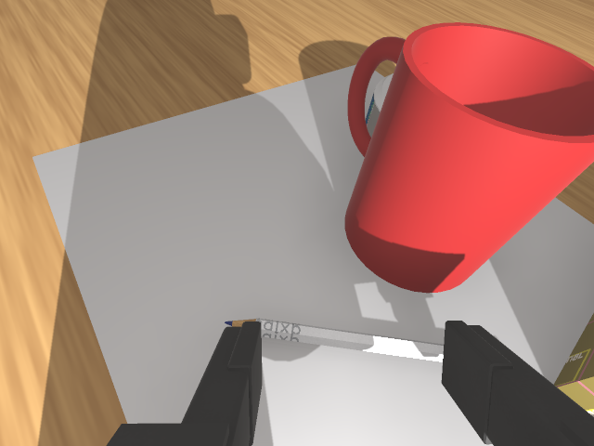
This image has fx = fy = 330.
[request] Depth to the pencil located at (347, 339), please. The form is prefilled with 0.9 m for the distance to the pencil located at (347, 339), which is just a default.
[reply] about 0.14 m
